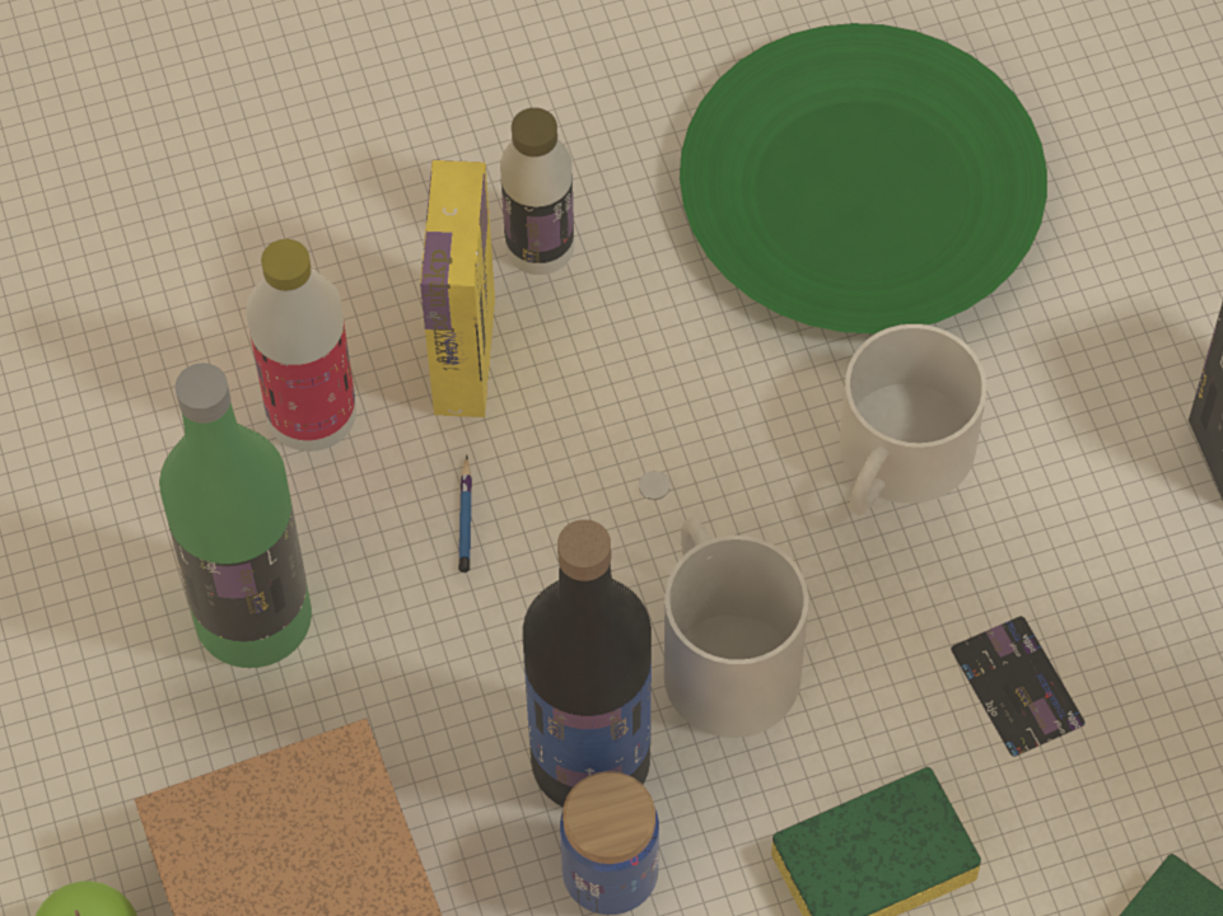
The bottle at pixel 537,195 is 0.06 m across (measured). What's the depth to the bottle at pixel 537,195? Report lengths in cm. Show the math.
True span ~ 6.0 cm, as given
Endpoints: (502, 192), (572, 189)
Span in pixels = sqrt((572 - 502)**2 + (192 - 189)**2) = 70 px
Focal length ~ 3500 px
Depth = focal length * true span / span in pixels = 3500 * 6.0 / 70 = 300.0 cm
